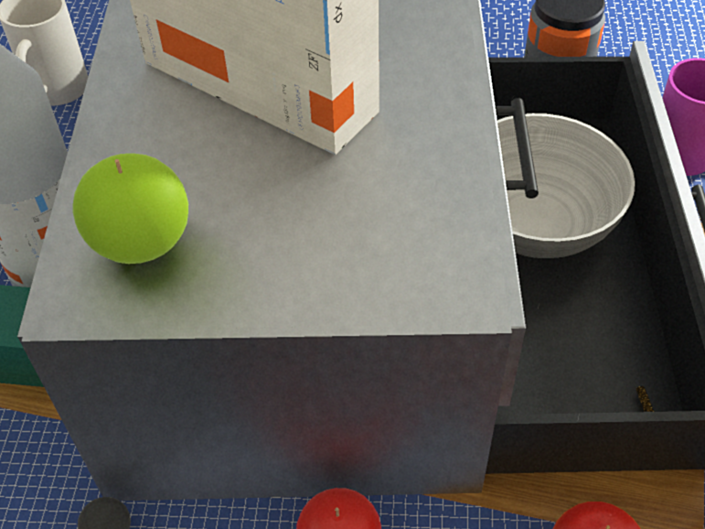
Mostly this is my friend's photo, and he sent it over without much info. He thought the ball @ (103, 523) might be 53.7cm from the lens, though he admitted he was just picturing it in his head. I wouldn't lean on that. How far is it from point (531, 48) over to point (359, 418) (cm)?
54 cm

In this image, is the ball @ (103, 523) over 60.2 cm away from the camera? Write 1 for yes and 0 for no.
1

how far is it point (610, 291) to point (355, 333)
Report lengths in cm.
38 cm

